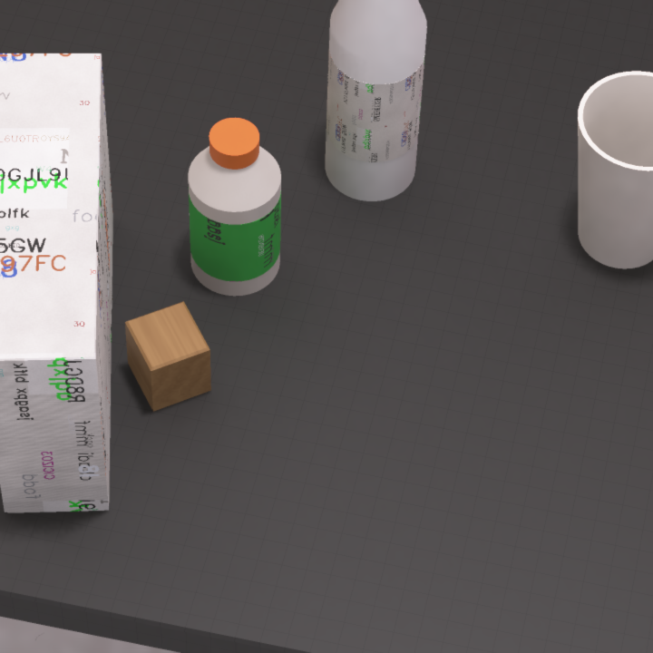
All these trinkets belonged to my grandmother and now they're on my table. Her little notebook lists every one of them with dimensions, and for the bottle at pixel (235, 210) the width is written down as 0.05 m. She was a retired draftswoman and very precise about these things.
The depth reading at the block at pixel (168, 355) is 1.32 m.
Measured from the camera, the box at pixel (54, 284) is 1.22 m away.
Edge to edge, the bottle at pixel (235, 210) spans 0.05 m.
